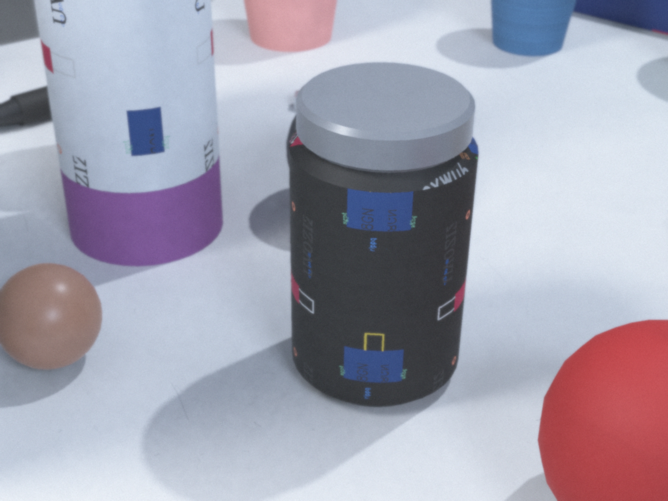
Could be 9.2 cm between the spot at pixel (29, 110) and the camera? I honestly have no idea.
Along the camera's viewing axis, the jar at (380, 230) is 35.1 cm out.
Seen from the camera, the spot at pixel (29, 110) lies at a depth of 59.7 cm.
